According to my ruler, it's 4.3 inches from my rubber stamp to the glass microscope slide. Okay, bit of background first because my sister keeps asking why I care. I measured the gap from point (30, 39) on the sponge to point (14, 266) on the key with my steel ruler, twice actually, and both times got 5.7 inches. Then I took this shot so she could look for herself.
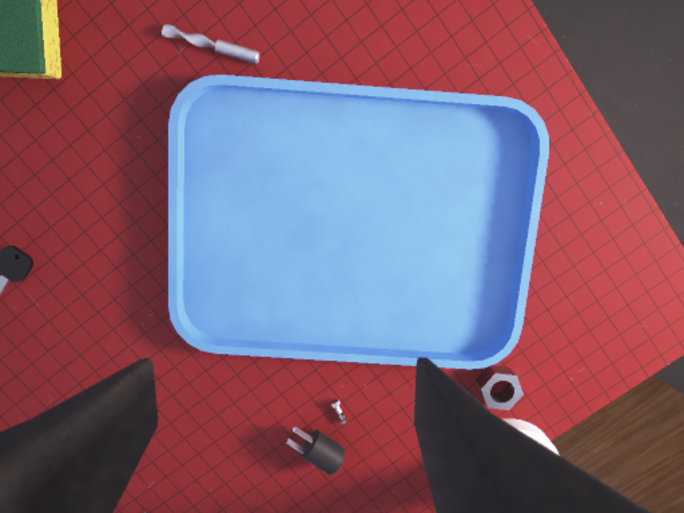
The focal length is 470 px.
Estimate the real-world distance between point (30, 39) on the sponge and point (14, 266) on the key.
5.7 inches

